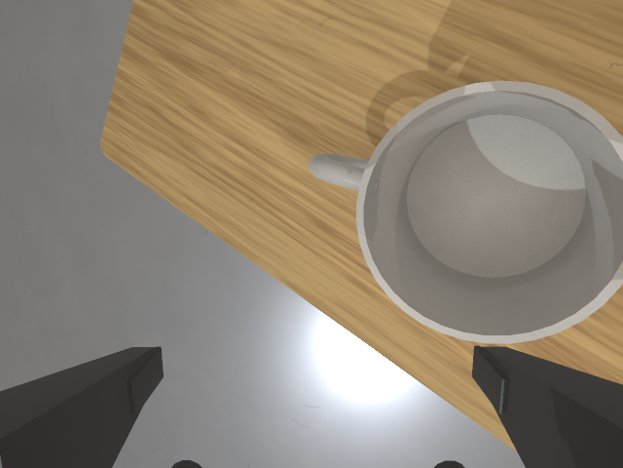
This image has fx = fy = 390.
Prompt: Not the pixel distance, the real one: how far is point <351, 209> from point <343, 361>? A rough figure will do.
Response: 10 cm

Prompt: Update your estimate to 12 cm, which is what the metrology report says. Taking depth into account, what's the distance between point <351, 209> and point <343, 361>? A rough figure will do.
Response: 12 cm

